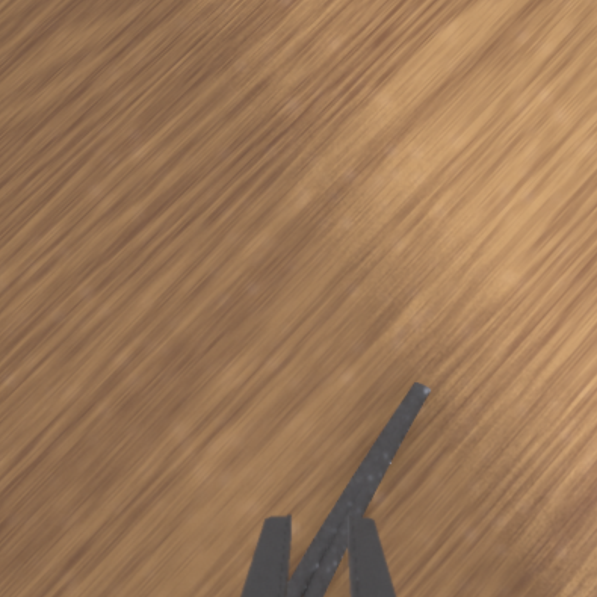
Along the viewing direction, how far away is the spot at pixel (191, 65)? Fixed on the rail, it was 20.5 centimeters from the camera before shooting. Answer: 20.5 centimeters
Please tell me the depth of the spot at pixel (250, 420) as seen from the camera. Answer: 17.3 centimeters
